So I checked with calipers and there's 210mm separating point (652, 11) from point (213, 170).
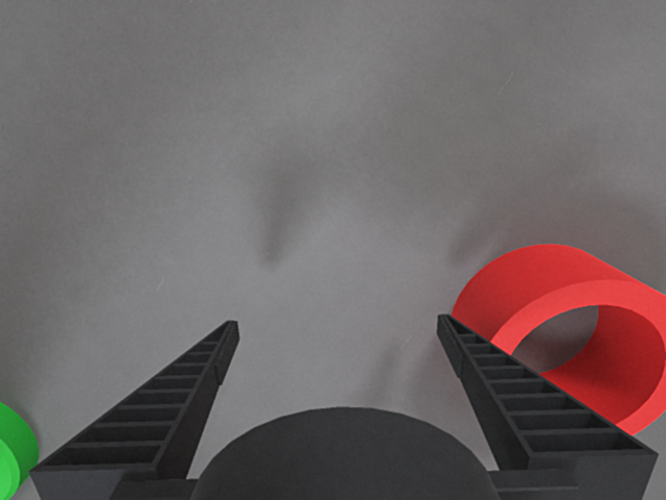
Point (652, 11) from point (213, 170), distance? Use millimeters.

210mm.

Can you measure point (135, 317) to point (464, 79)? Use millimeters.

~215mm.

